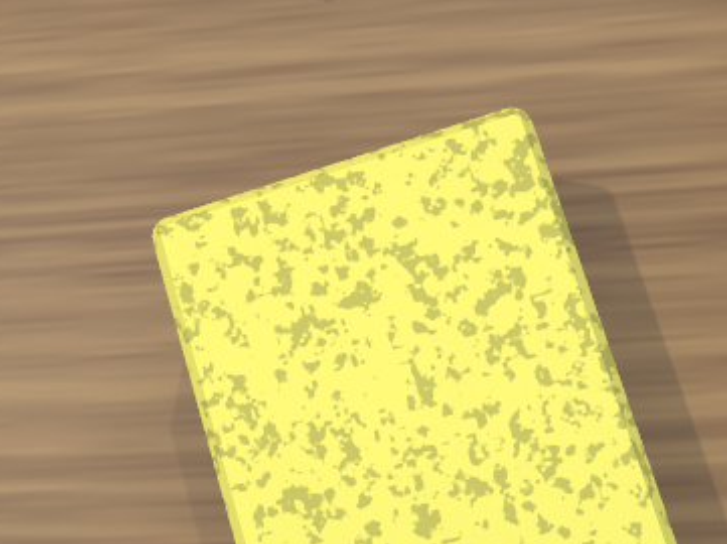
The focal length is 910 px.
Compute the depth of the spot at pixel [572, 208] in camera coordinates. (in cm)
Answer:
~18.6 cm
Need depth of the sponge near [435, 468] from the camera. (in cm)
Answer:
~14.3 cm
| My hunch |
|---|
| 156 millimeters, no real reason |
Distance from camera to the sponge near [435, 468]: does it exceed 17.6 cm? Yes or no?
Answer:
no
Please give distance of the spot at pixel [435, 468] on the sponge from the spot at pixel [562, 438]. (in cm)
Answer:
~2 cm
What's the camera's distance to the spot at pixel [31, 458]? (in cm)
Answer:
~18.3 cm
